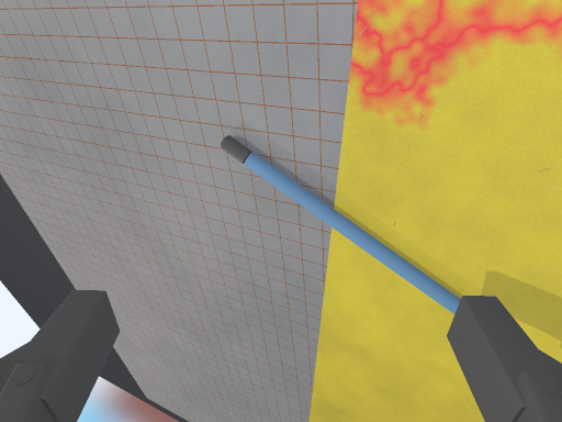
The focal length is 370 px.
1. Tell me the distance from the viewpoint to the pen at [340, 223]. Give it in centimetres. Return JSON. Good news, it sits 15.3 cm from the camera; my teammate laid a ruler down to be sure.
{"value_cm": 15.3}
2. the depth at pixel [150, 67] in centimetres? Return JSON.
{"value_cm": 15.8}
